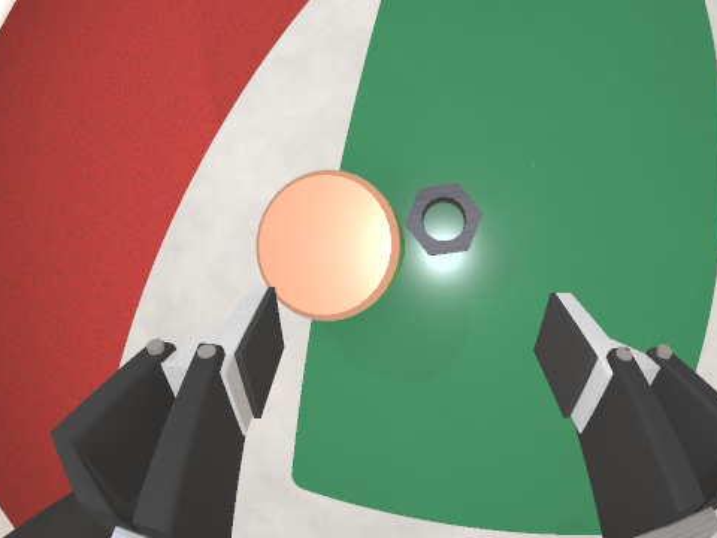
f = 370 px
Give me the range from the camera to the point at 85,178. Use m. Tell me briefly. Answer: The distance from the camera to the point at 85,178 is 1.316 meters.
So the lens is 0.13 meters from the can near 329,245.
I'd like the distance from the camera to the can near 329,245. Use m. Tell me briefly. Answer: Measured from the camera, the can near 329,245 is 0.13 meters away.
